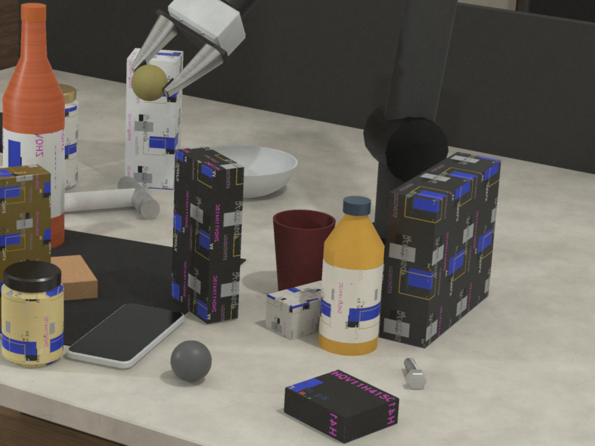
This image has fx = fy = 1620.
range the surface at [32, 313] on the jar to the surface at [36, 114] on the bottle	0.38 meters.
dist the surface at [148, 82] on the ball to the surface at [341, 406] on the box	0.51 meters.
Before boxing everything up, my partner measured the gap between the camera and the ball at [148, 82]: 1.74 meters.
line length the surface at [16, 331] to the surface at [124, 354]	0.11 meters.
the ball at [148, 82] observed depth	1.74 meters.
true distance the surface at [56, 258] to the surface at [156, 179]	0.35 meters.
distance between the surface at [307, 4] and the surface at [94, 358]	1 meter.
